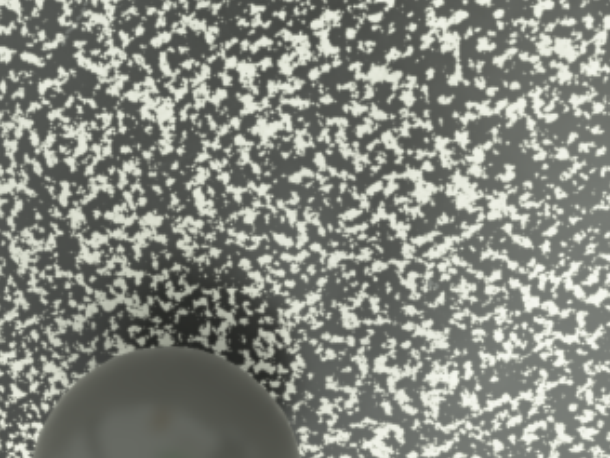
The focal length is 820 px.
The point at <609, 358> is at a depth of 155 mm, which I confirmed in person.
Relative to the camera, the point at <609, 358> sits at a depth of 155 mm.
